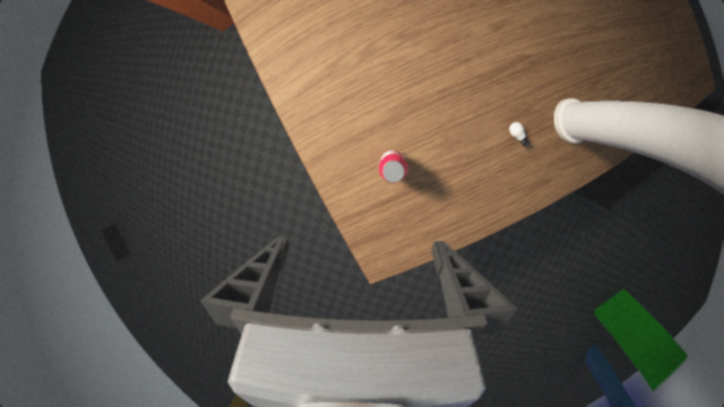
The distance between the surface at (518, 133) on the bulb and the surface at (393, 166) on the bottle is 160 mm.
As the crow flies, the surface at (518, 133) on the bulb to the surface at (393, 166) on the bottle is 160 mm.
